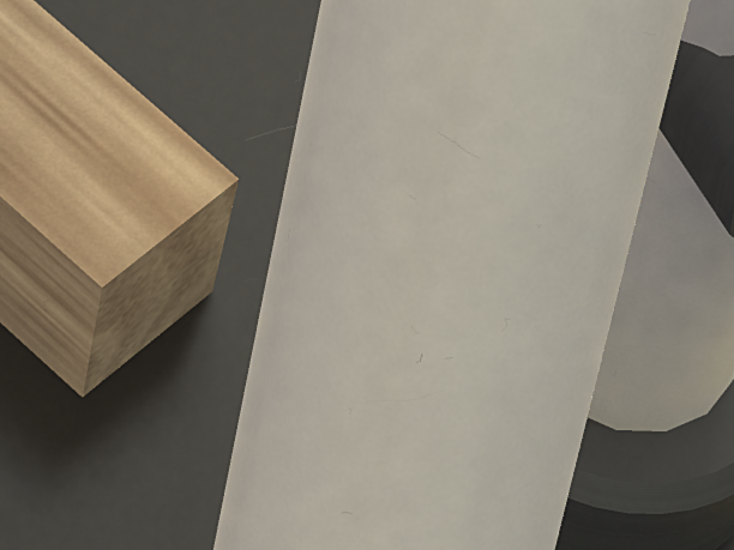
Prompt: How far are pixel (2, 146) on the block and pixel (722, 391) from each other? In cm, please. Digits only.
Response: 13.8

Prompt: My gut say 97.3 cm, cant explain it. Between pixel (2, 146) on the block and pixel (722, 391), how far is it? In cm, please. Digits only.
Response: 13.8

